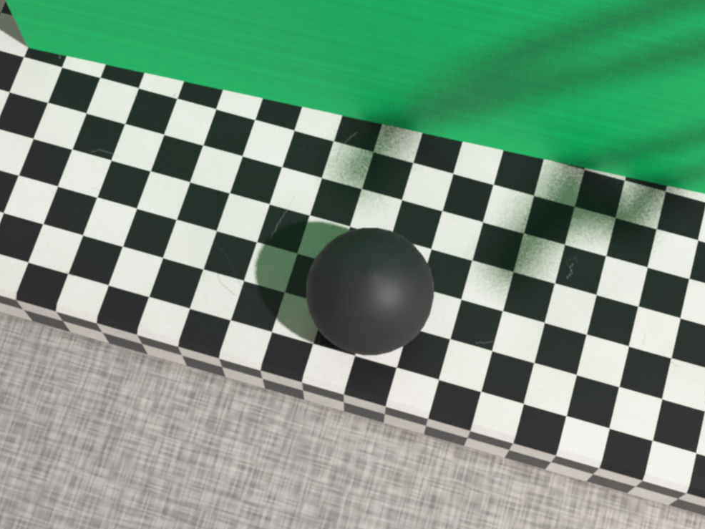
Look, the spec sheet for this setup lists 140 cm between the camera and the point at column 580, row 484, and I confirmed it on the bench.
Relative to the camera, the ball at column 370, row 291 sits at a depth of 48 cm.
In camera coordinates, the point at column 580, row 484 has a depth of 140 cm.
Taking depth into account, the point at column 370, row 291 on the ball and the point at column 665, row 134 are 13 cm apart.
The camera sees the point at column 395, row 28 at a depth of 48 cm.
